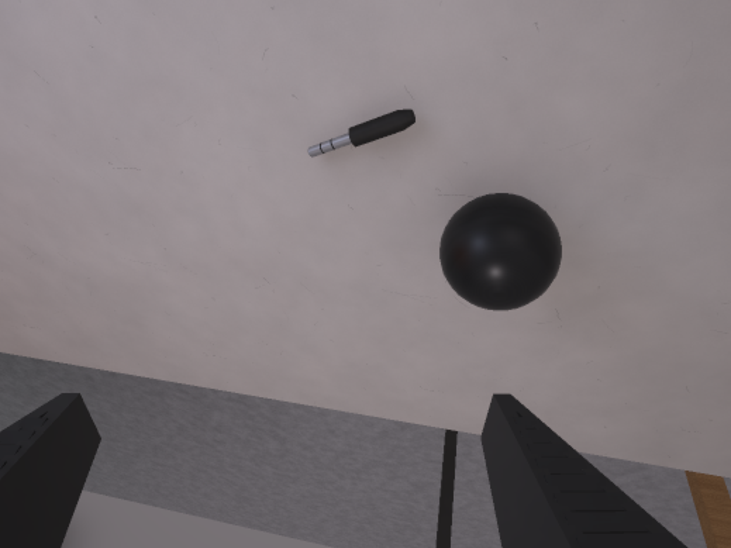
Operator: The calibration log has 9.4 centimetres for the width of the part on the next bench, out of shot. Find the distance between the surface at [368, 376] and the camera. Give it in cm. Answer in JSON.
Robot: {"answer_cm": 44.3}
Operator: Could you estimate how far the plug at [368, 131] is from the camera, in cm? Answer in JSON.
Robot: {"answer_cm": 24.6}
